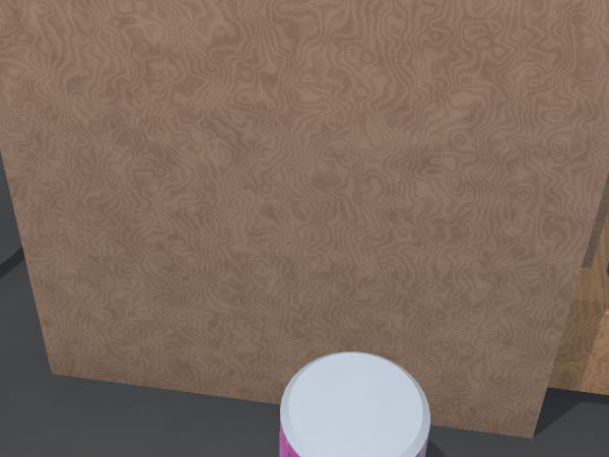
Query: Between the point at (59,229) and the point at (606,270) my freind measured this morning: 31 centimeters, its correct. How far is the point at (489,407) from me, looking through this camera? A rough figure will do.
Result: about 50 centimeters
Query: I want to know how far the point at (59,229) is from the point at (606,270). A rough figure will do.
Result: 31 centimeters
